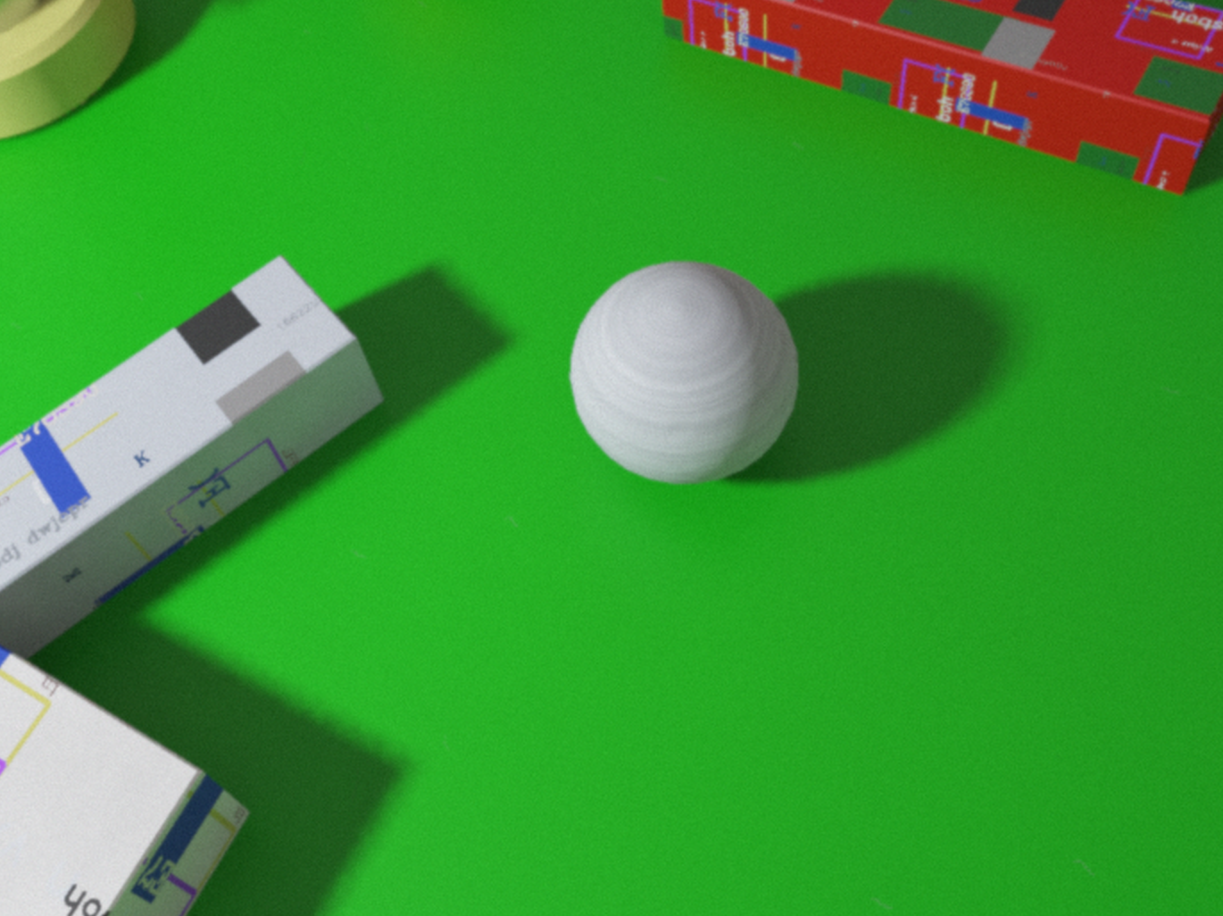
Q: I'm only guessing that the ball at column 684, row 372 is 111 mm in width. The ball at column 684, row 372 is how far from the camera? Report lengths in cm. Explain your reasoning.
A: Real size ≈ 6.0 cm
Endpoints: (572, 372), (797, 372)
Size in pixels = 797 - 572 = 225 px
Focal length ≈ 1310 px
Depth = focal length · real size / size in pixels = 1310 · 6.0 / 225 = 34.9 cm
